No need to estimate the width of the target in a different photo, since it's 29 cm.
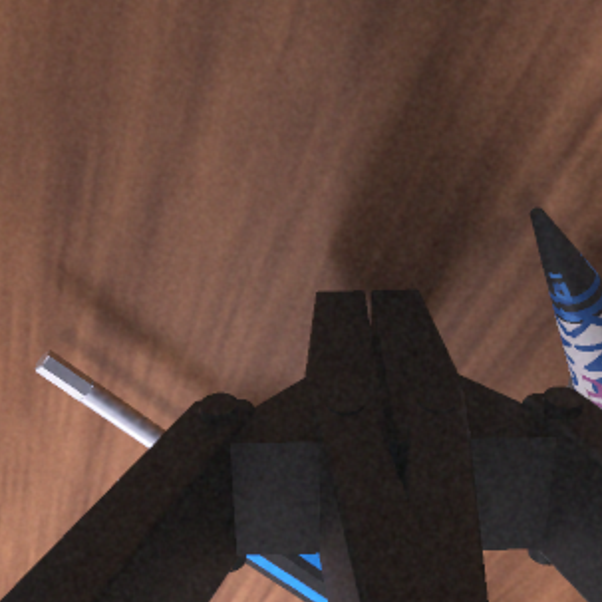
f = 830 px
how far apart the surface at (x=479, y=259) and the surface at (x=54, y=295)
7.7 cm

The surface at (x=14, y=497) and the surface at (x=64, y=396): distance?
5.4 cm

